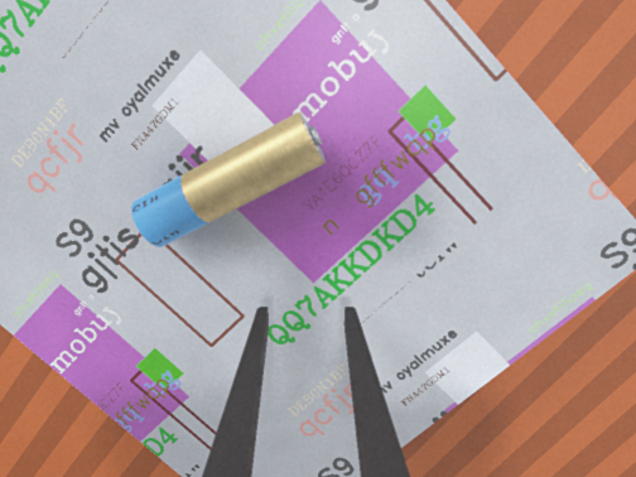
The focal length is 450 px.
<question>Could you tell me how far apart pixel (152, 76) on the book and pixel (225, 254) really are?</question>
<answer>Around 52 mm.</answer>
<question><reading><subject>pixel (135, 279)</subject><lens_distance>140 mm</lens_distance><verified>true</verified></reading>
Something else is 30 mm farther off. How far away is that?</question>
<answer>170 mm.</answer>
